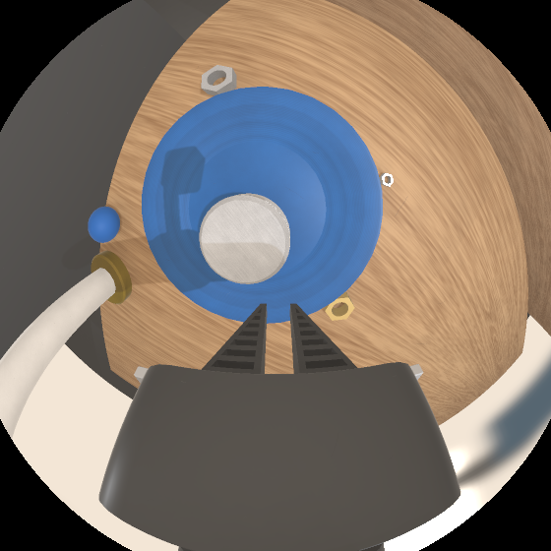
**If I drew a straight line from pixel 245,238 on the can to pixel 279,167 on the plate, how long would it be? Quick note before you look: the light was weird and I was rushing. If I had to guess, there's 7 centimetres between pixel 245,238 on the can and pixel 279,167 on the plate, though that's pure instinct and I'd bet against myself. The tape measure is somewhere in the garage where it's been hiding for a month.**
7.7 centimetres

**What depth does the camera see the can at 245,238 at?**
16.3 centimetres

